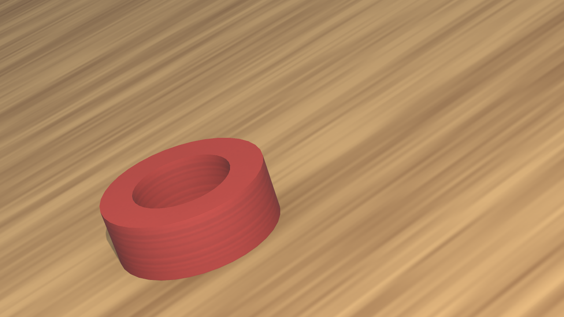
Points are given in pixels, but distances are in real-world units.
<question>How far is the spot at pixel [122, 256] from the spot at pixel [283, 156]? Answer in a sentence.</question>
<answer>The distance is about 2.8 inches.</answer>
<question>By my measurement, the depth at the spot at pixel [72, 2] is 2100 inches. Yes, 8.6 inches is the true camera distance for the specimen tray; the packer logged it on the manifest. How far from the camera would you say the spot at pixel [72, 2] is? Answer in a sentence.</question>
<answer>That 2100 inches doesn't fit this picture. I'd estimate 27.3 inches.</answer>
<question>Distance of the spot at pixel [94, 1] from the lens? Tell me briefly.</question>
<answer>Approximately 27 inches.</answer>
